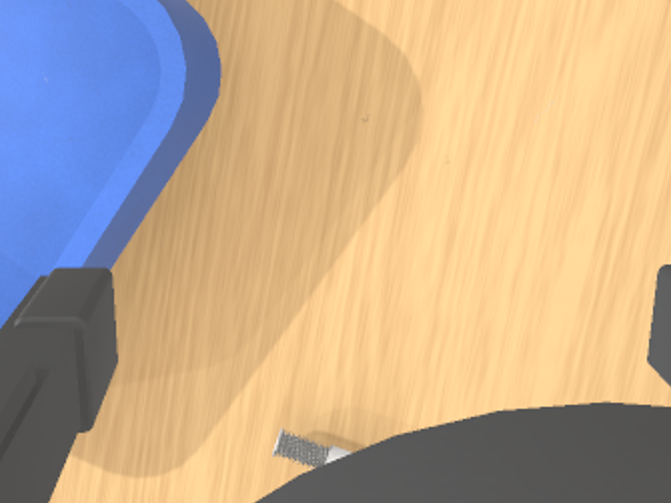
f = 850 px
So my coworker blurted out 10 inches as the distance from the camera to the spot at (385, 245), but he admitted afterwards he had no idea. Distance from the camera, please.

8.5 inches

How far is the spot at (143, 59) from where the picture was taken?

8.2 inches

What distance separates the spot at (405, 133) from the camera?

8.2 inches

